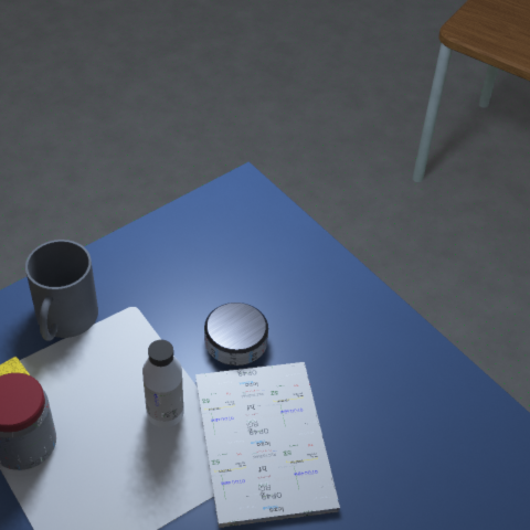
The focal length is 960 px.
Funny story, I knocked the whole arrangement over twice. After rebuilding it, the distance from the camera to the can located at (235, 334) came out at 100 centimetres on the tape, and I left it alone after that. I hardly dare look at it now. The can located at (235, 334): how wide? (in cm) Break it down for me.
Depth = 100.0 cm, as given
Opposite edges: (204, 334), (267, 334)
Apparent size = 267 - 204 = 63 px
Actual size = depth * apparent size / focal length = 100.0 * 63 / 960 = 6.6 cm
